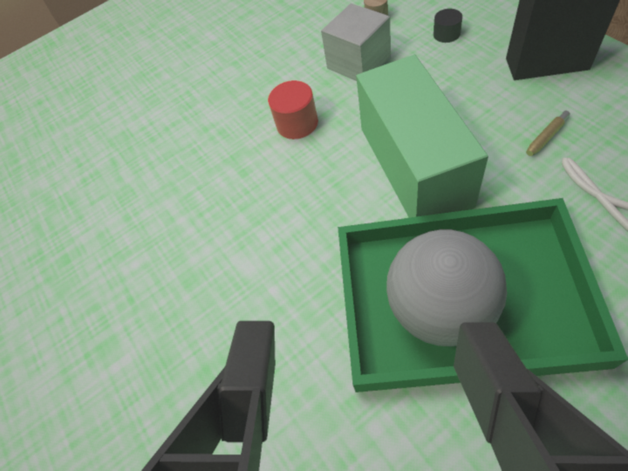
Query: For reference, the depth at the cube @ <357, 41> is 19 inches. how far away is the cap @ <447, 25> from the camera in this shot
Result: 20.4 inches
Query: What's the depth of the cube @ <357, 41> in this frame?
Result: 19 inches
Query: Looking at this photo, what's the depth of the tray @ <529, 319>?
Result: 14.2 inches
